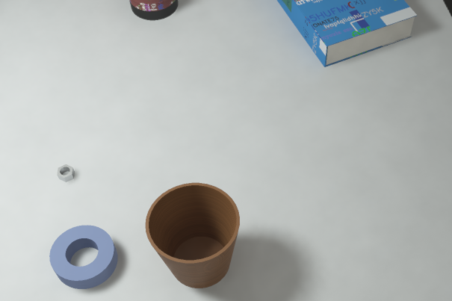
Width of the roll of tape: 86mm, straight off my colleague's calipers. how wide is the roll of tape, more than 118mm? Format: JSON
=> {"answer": false}
